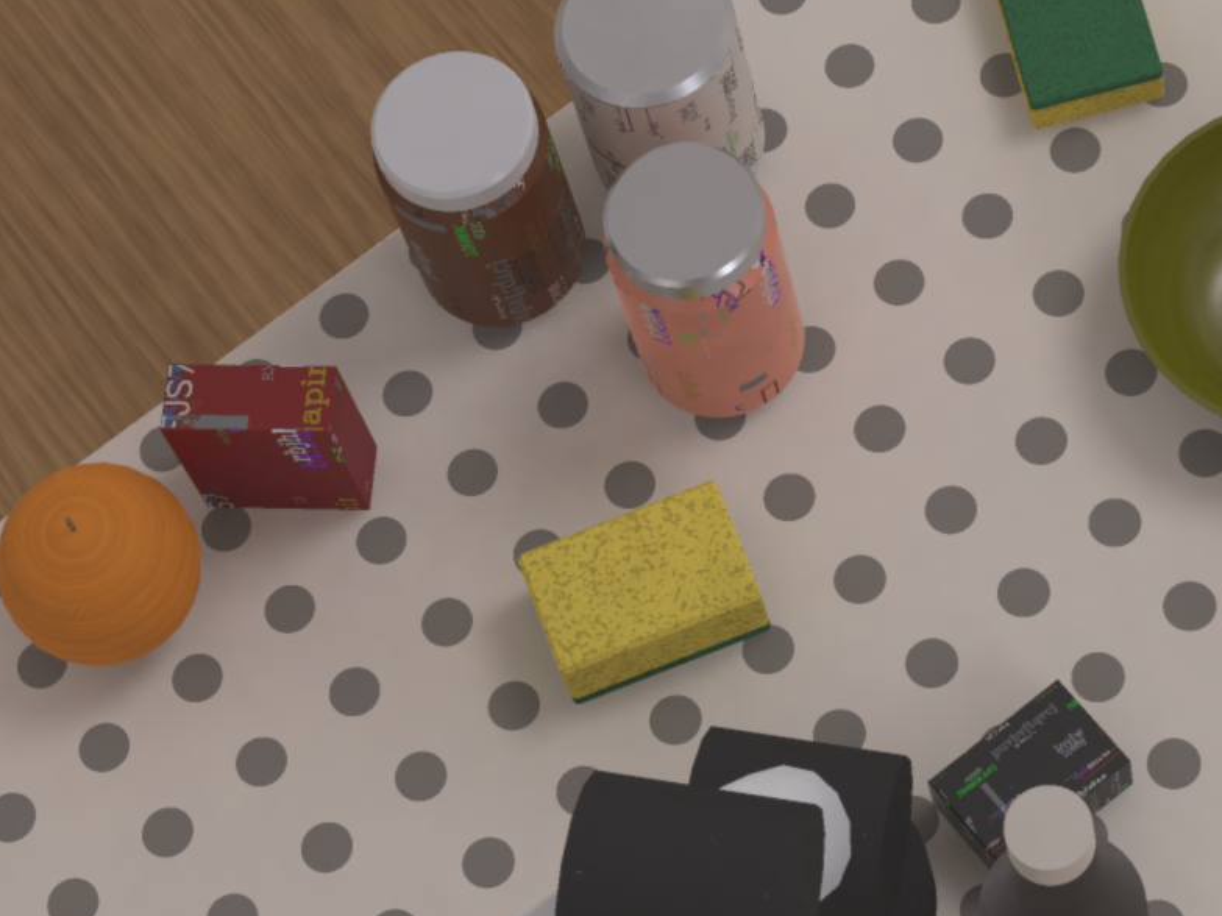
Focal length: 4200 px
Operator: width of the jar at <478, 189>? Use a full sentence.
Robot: For the jar at <478, 189>, the width is 7 cm.
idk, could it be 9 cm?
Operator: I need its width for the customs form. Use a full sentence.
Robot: Measured across, the jar at <478, 189> comes to 7 cm.
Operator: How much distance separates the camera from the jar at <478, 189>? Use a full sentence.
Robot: Along the camera's viewing axis, the jar at <478, 189> is 166 cm out.
